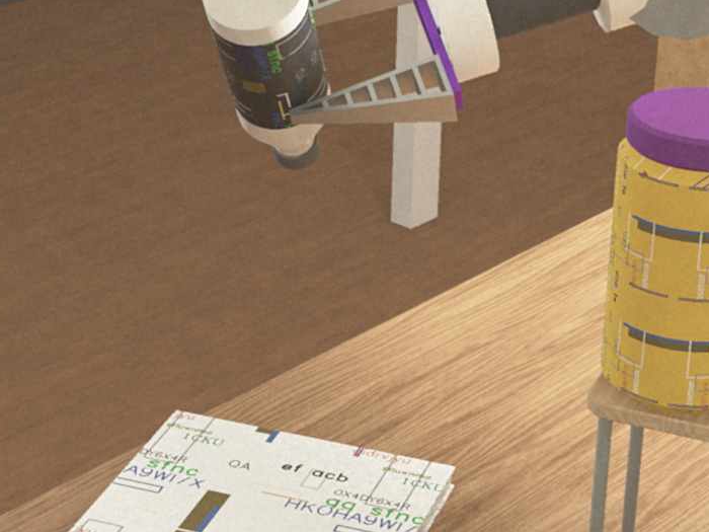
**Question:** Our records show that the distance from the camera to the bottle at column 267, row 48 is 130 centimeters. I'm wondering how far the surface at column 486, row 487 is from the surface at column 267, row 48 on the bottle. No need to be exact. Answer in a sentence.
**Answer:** The straight-line distance between the surface at column 267, row 48 on the bottle and the surface at column 486, row 487 is 31 centimeters.

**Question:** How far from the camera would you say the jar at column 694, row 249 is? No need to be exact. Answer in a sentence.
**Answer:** Along the camera's viewing axis, the jar at column 694, row 249 is 98 centimeters out.

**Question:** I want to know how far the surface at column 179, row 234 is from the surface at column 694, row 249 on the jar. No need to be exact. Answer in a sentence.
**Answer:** From the surface at column 694, row 249 on the jar to the surface at column 179, row 234 it is 285 centimeters.

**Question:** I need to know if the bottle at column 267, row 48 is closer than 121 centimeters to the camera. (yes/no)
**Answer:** no

